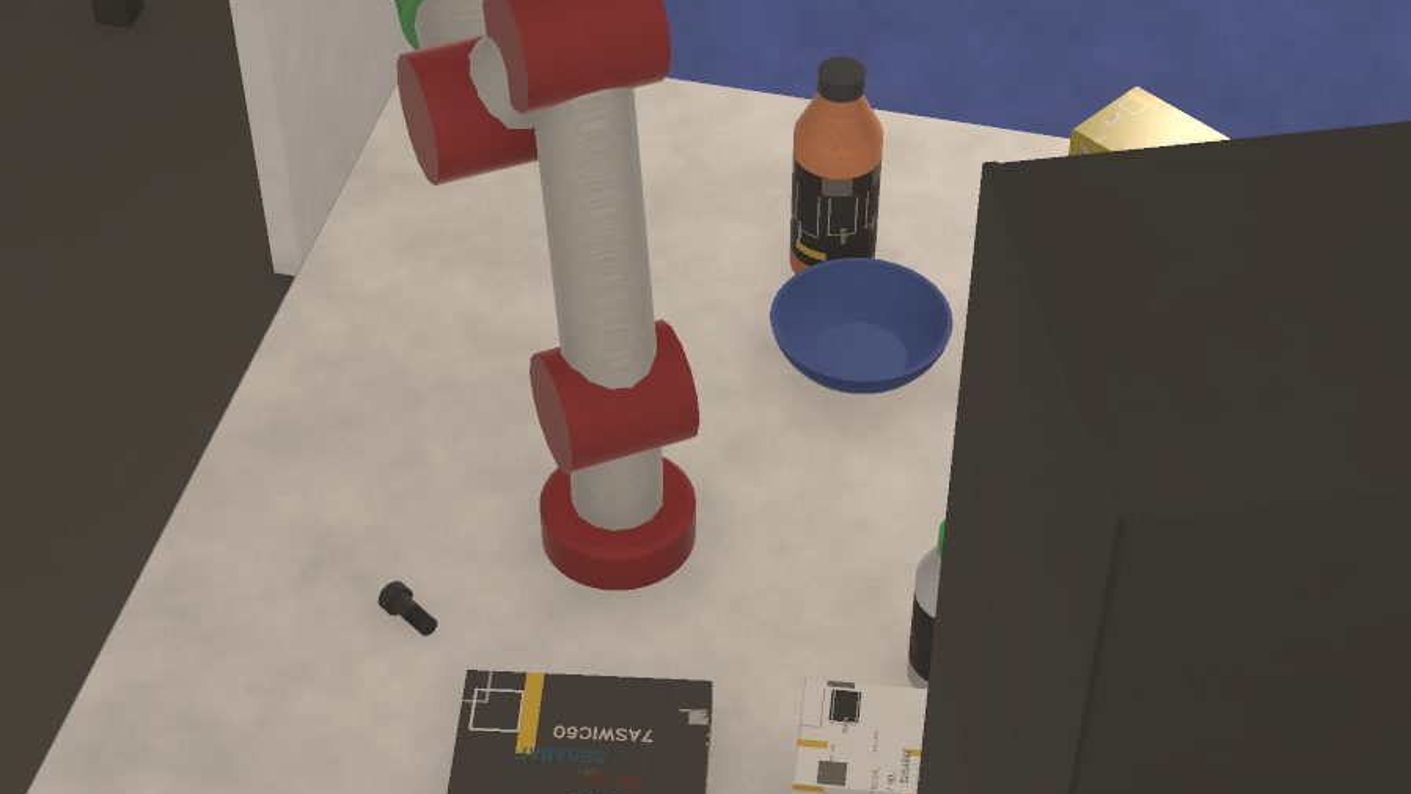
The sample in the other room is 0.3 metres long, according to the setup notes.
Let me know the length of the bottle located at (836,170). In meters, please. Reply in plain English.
It's 0.13 metres long.
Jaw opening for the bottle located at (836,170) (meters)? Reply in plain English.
Somewhere near 0.06 metres.
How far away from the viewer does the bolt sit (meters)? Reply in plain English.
Close to 1.44 metres.
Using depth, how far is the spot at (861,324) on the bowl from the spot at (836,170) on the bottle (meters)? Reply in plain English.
It comes to 0.1 metres.
